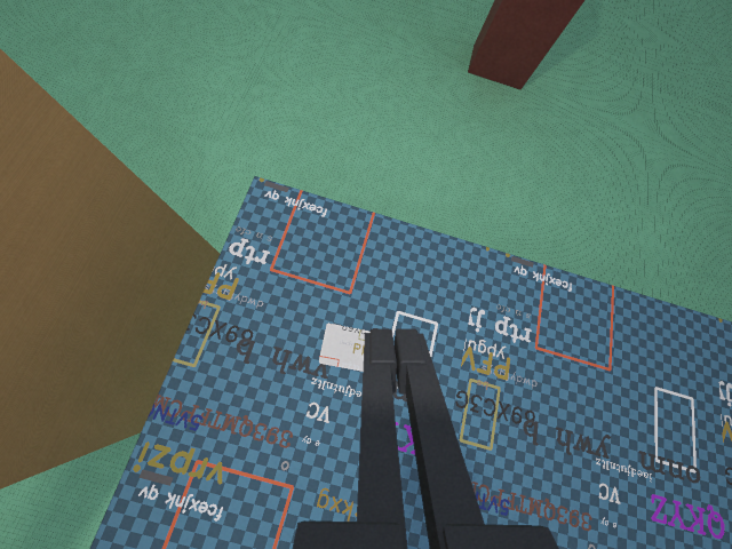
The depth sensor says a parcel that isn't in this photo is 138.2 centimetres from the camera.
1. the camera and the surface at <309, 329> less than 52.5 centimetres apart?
Yes.
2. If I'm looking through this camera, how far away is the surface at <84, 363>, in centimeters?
62.2
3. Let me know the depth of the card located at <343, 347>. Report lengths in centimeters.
40.9
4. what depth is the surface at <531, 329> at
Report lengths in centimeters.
44.7
